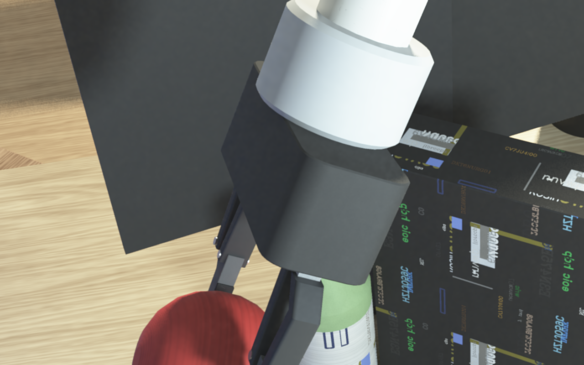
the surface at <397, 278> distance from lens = 0.774 metres.
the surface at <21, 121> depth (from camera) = 2.711 metres.
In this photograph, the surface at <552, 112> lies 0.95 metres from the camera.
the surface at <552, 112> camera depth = 0.95 metres.
